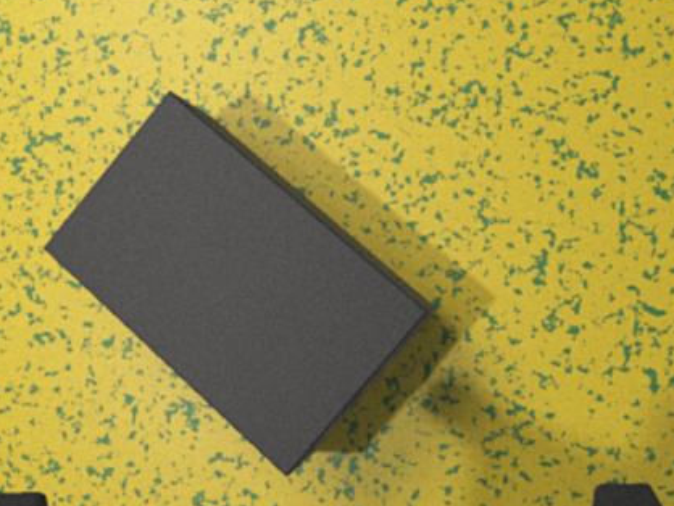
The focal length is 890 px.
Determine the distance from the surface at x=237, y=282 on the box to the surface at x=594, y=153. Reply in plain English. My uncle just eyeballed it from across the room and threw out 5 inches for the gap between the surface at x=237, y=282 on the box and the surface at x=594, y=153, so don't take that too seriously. Just about 4 inches.
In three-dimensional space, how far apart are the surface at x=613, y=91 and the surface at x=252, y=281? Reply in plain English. 5 inches or so.
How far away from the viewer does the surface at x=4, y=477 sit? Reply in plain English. The surface at x=4, y=477 sits about 12 inches away.
